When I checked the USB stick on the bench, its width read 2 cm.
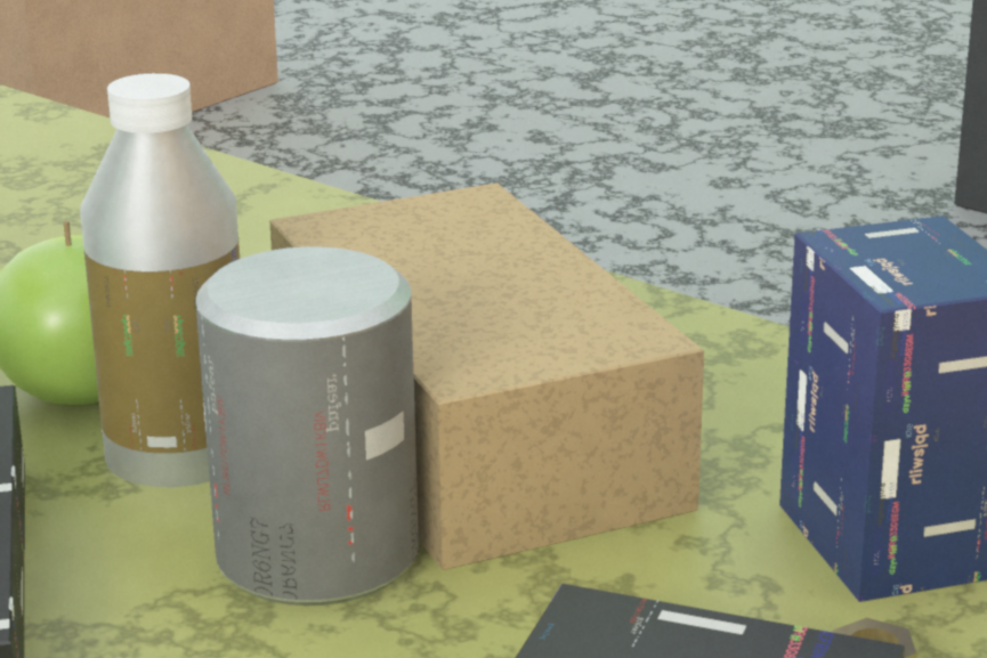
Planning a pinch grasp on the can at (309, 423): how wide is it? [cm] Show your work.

Distance from the camera: about 73.3 cm
Edges: (205, 429), (414, 423)
Apparent size = sqrt((414 - 205)^2 + (429 - 423)^2) = 209 px
Focal length: about 2100 px
Physical size = distance from the camera * apparent size / focal length = 73.3 * 209 / 2100 = 7.3 cm
